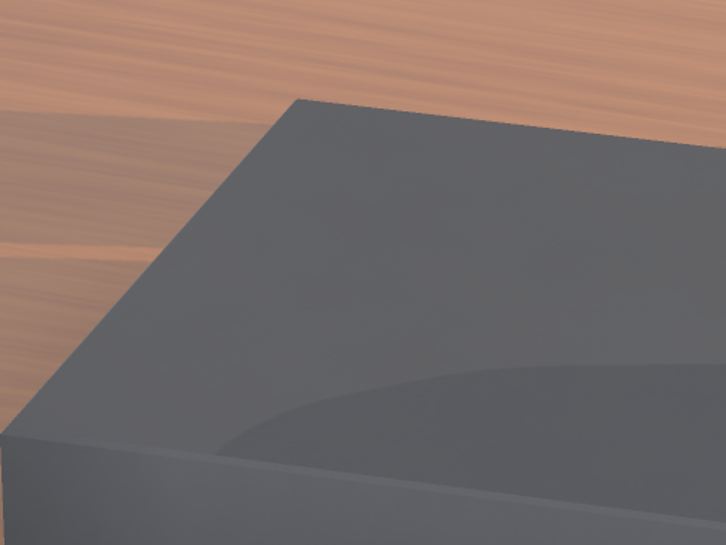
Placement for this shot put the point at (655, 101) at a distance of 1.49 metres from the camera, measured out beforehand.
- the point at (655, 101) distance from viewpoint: 1.49 metres
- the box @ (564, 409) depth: 1.25 metres
